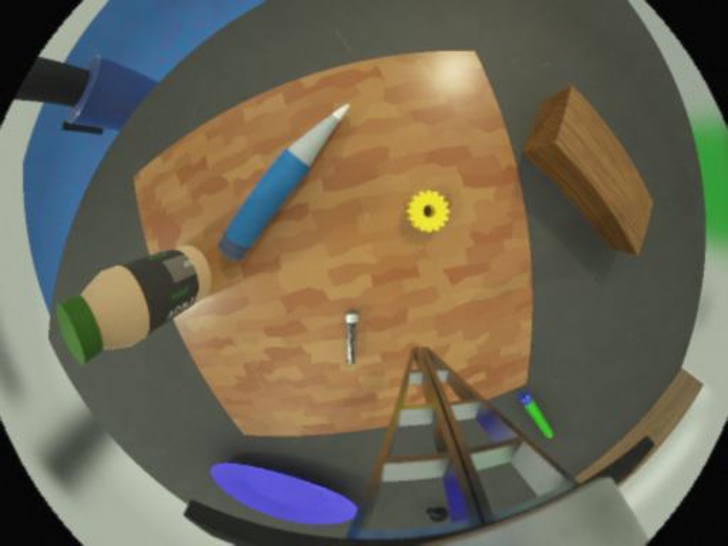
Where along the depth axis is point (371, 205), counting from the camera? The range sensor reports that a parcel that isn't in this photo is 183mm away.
134mm

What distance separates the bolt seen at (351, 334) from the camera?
147mm

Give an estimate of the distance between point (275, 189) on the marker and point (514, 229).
145mm

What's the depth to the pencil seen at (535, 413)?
169mm

